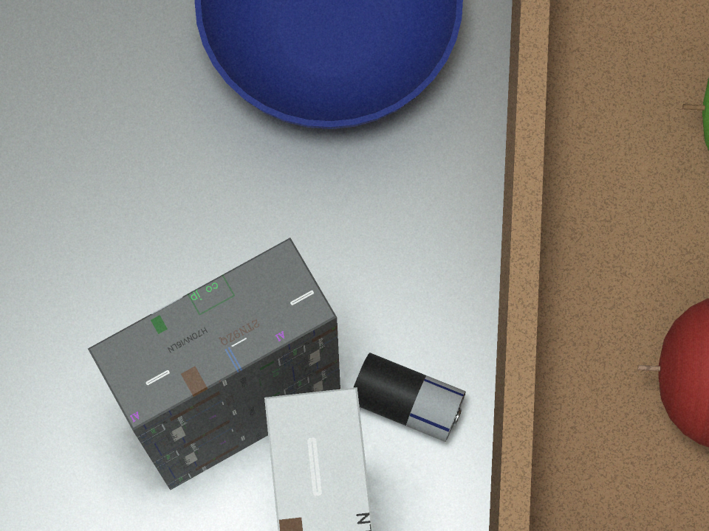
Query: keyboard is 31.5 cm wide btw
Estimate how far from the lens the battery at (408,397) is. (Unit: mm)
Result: ~960 millimeters
